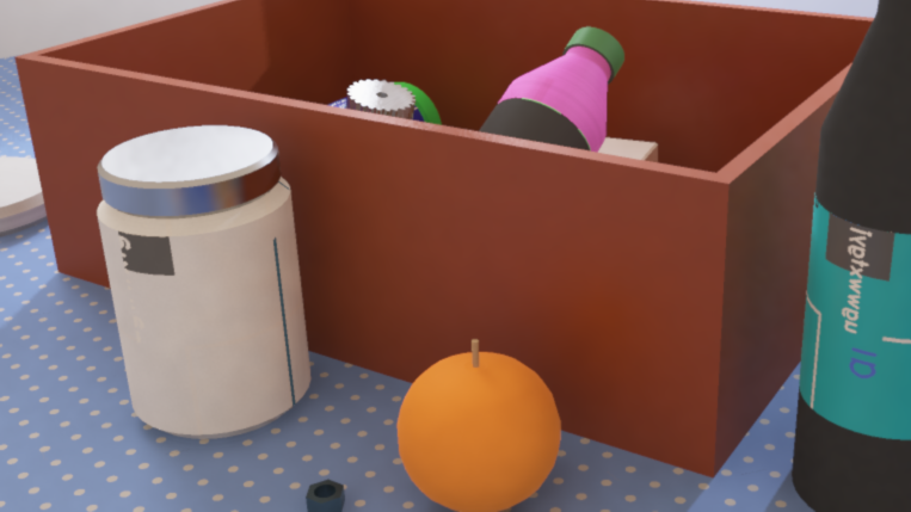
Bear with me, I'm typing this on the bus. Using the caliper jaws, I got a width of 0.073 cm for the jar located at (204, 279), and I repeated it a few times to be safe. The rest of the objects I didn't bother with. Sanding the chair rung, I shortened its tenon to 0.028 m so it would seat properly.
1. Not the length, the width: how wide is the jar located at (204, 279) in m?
I think there's been a mix-up: it looks like 0.073 m, not 0.073 cm.
